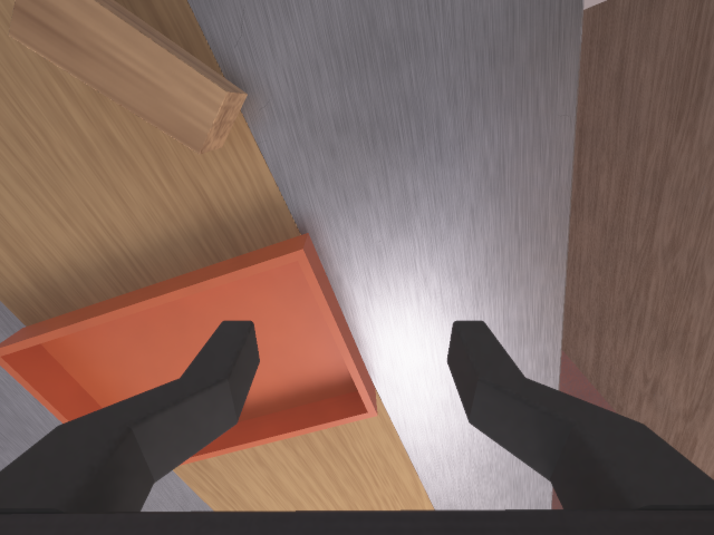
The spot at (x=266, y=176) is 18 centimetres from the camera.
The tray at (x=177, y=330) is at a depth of 22 centimetres.
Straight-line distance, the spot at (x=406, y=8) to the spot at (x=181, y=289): 17.9 centimetres.
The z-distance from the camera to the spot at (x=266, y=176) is 18 centimetres.
